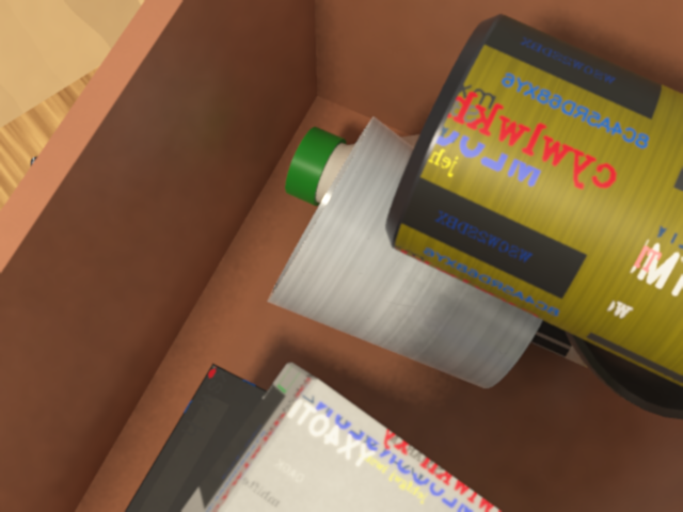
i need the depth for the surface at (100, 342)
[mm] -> 379 mm
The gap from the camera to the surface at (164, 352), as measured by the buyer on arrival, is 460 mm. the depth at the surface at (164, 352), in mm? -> 460 mm
